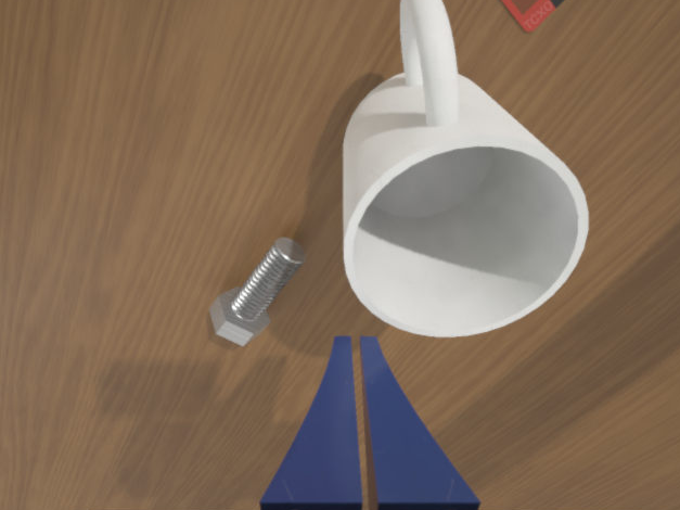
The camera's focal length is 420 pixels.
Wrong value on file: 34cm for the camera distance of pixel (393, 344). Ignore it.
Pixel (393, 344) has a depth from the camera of 29.5cm.
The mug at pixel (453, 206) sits 22.8cm from the camera.
